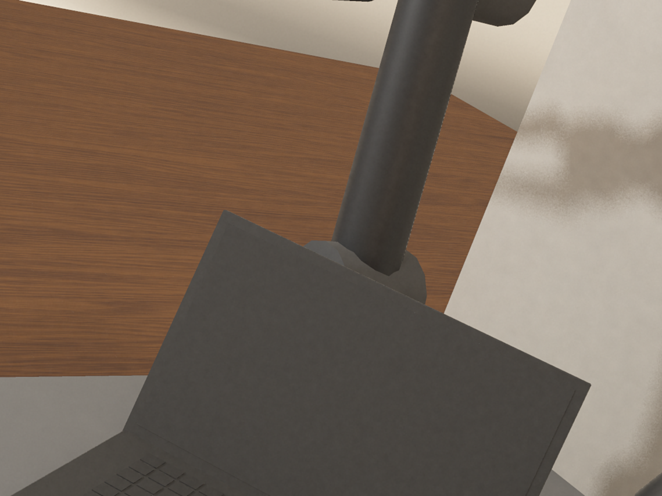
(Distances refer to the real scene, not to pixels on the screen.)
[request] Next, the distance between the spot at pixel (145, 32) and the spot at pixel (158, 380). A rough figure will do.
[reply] approximately 485 centimetres
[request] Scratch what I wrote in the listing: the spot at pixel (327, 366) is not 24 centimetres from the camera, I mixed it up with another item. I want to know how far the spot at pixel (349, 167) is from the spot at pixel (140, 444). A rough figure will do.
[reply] approximately 382 centimetres
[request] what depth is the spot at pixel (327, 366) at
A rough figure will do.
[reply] approximately 115 centimetres
